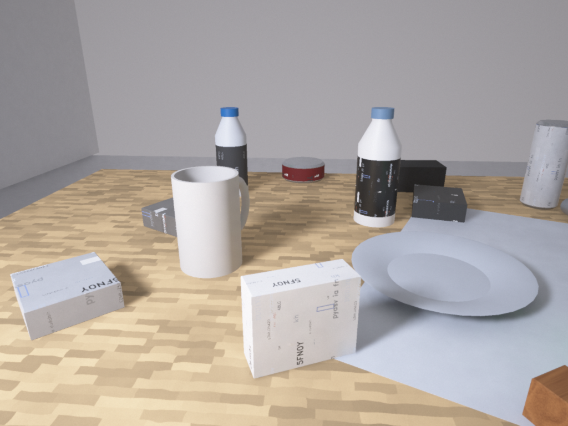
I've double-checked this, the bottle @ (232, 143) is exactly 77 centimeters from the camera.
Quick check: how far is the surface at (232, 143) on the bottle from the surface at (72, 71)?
584.3 centimeters
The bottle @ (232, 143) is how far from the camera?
77 centimeters
